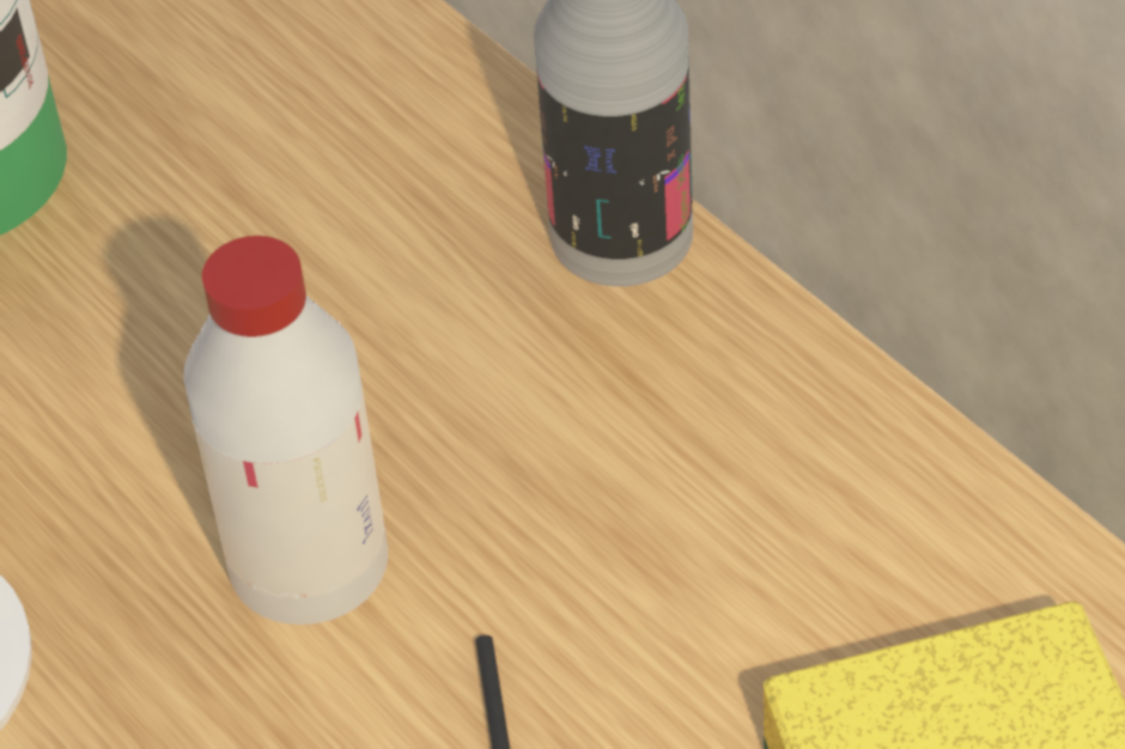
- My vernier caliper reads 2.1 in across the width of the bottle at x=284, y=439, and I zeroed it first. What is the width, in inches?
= 2.1
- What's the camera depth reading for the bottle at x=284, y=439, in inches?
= 36.1
